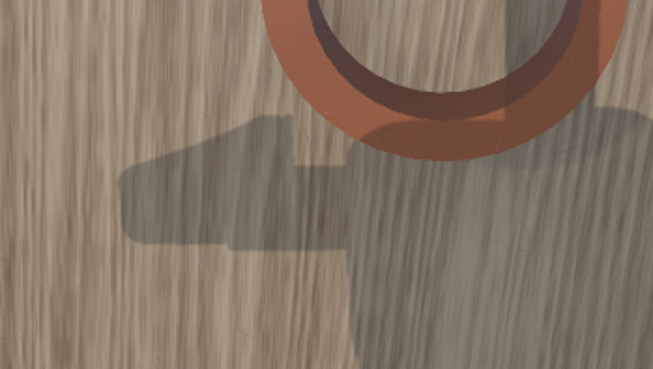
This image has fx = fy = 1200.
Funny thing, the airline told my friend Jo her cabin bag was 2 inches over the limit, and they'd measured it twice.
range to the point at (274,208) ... 15 inches
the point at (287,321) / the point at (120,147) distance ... 3.1 inches
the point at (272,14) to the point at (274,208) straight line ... 2.9 inches
